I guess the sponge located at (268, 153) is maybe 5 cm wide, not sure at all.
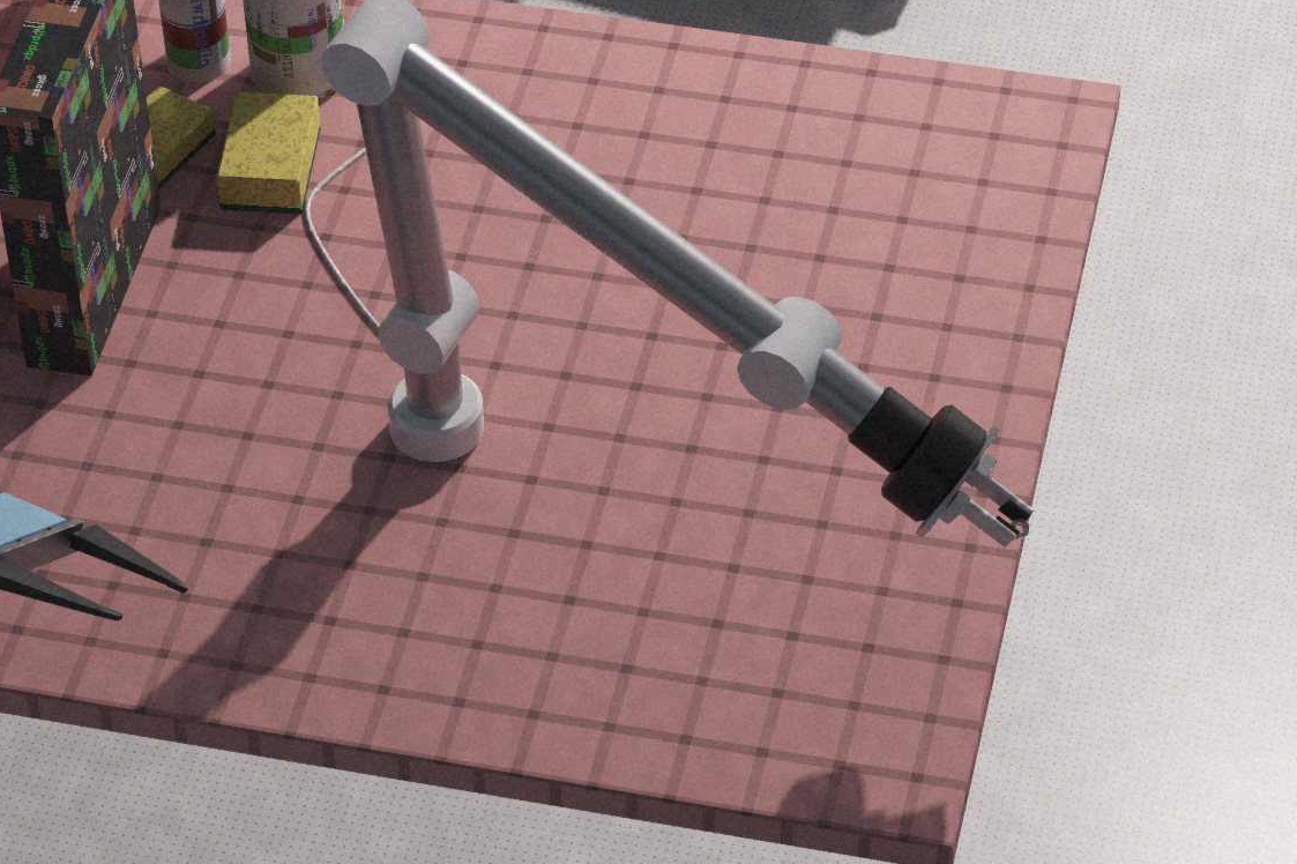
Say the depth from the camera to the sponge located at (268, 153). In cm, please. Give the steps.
Physical size ~ 7.6 cm
Opposite edges: (224, 143), (312, 162)
Size in the image = sqrt((312 - 224)**2 + (162 - 143)**2) = 90 px
Focal length ~ 4360 px
Distance from the camera = focal length * physical size / size in the image = 4360 * 7.6 / 90 = 368.2 cm
